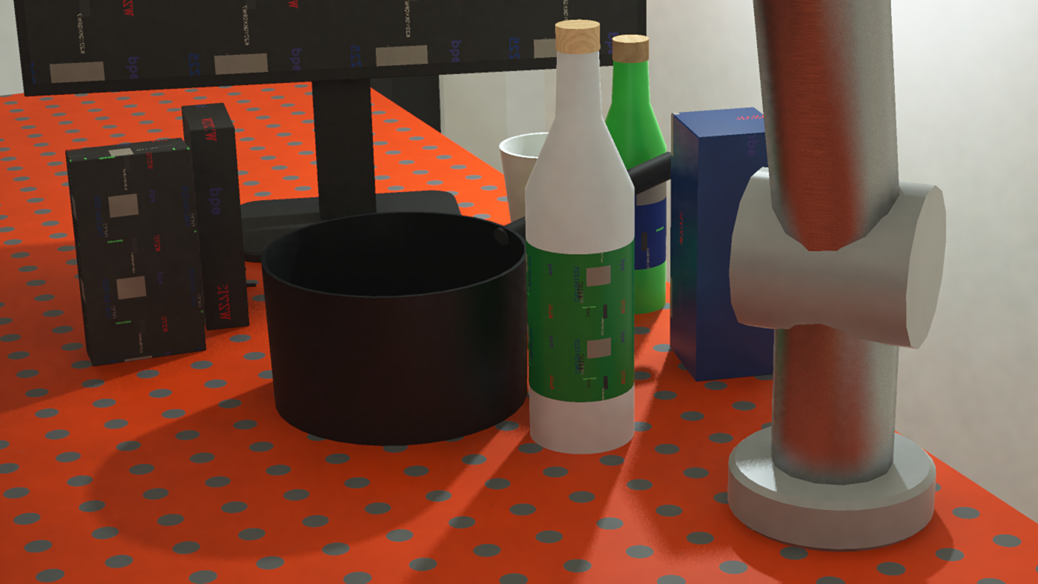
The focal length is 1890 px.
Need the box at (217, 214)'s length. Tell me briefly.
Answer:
The span of the box at (217, 214) along its longest direction is 0.19 metres.
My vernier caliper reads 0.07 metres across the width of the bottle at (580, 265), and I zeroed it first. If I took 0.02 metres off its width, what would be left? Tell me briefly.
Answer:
That would be 0.05 metres.
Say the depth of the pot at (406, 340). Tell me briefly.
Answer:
The camera is separated from the pot at (406, 340) by 1.25 metres.
